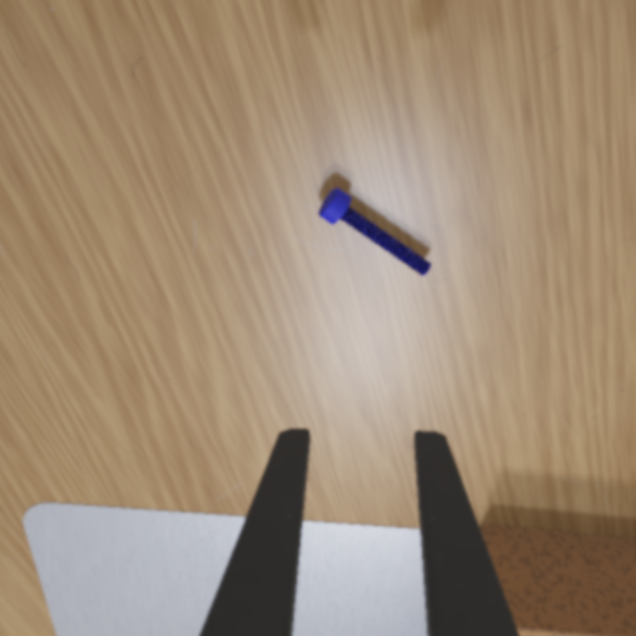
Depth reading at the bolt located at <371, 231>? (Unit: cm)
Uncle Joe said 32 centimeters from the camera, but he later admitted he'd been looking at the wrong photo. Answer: 22.6 centimeters
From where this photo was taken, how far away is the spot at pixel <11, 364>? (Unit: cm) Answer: 28.4 centimeters
